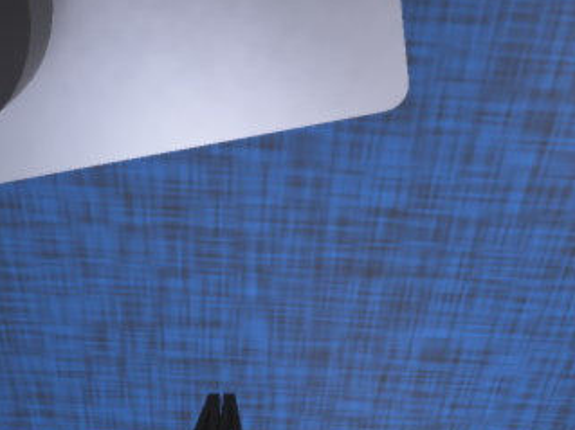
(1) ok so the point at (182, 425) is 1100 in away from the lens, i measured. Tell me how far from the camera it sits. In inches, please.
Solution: About 13.5 in, going by the photo. Is 1100 in a typo?
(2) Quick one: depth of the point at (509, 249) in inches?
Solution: 11.3 in.
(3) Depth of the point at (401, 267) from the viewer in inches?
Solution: 11.5 in.
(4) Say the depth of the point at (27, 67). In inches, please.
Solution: 8.8 in.
